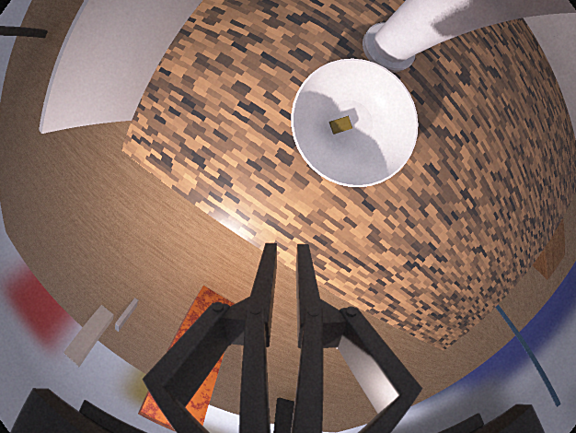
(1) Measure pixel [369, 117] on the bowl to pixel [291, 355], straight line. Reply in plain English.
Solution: Roughly 210.3 cm in a straight line.
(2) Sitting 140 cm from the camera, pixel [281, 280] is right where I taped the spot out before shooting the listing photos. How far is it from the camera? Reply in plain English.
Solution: It's 140 cm away.
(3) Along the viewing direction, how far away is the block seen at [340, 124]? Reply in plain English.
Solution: 30.6 cm from the camera.
